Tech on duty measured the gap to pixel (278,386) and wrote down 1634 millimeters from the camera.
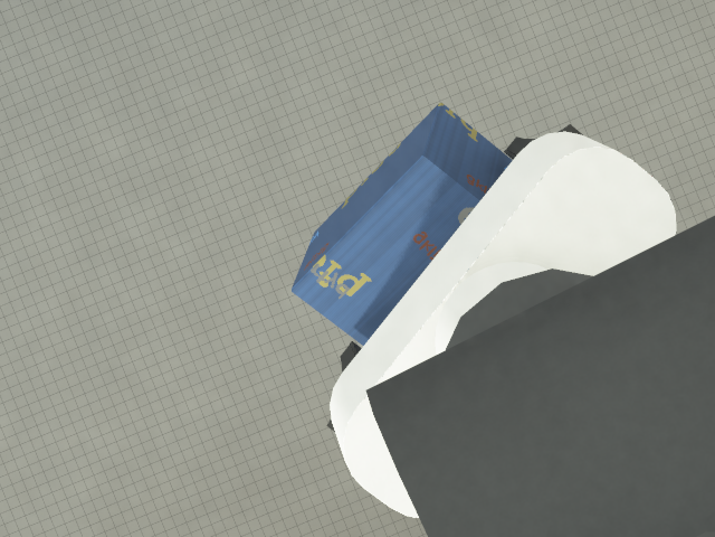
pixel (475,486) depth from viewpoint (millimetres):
327
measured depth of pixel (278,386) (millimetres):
1634
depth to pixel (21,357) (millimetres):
1640
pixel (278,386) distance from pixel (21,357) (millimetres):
270
